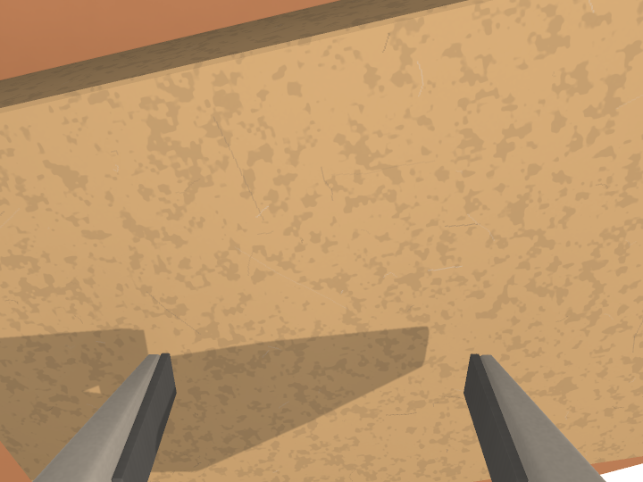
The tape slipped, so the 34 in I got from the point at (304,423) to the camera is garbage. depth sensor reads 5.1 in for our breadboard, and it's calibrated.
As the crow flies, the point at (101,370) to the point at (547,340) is 4.5 in.
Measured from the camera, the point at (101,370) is 5.3 in away.
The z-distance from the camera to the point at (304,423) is 5.8 in.
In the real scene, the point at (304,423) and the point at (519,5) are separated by 4.5 in, point to point.
